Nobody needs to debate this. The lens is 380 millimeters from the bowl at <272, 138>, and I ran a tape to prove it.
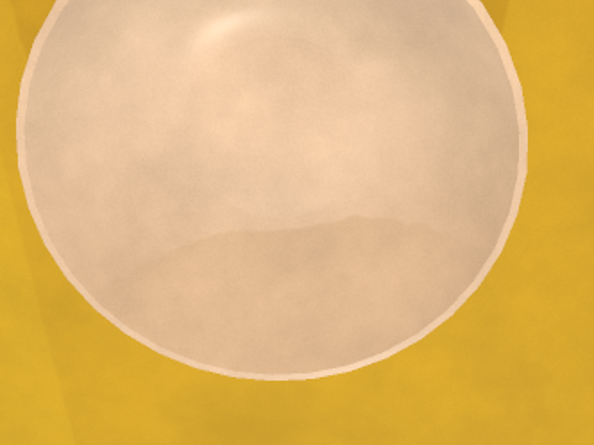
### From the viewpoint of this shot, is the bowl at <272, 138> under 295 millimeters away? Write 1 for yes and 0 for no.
0

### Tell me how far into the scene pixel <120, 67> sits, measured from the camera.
Roughly 350 millimeters.

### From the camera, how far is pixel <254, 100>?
Roughly 372 millimeters.

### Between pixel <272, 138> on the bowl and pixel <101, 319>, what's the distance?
Roughly 150 millimeters.

